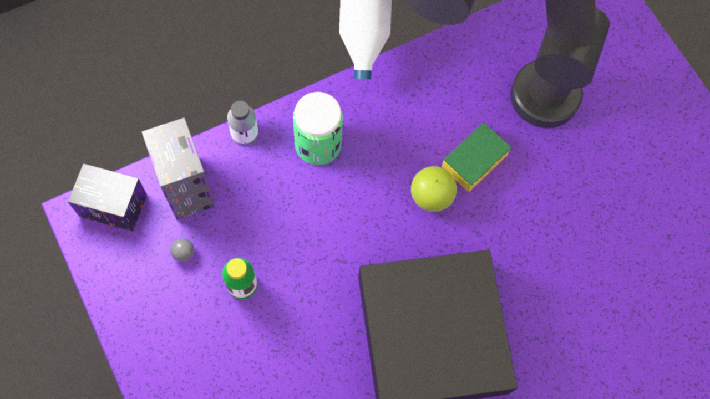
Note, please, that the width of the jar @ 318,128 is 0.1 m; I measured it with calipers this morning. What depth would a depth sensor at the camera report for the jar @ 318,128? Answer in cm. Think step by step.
True size ≈ 10.0 cm, as given
Opposite edges: (294, 128), (341, 128)
Size in pixels = 341 - 294 = 47 px
Focal length ≈ 870 px
Depth = focal length · true size / size in pixels = 870 · 10.0 / 47 = 185.1 cm
